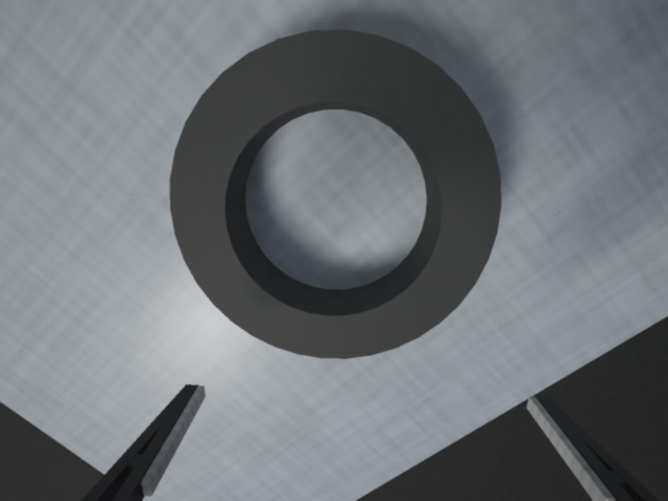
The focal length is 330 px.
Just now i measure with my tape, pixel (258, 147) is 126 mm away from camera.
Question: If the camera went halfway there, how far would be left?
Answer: 63 mm.

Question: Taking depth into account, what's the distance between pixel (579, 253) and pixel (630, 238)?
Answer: 20 mm.

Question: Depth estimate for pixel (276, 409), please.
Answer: 173 mm.

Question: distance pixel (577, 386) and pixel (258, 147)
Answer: 186 mm.

